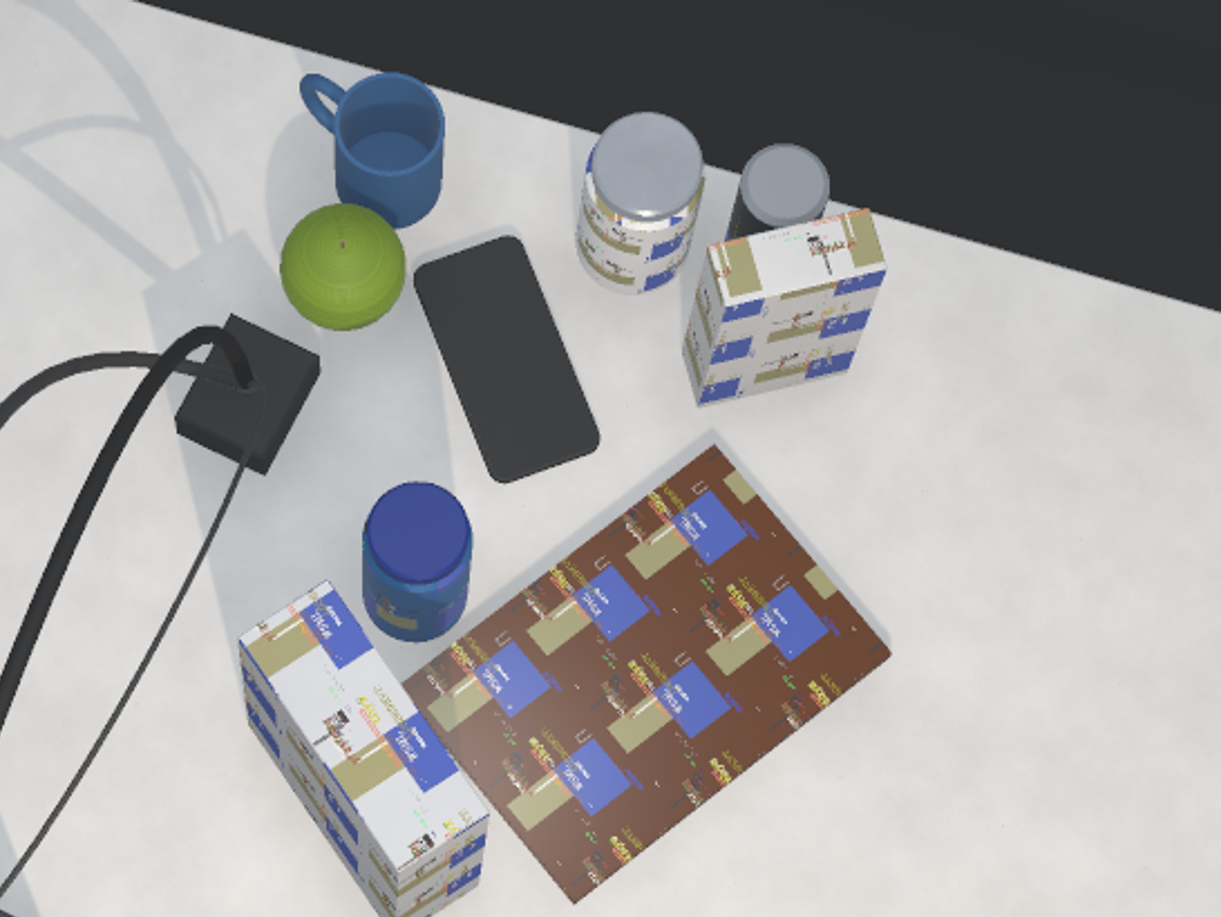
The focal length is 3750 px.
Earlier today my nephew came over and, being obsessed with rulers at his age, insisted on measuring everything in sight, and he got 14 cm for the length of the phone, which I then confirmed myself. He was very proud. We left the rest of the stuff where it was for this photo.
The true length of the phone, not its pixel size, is 14 cm.
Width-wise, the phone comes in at 7 cm.
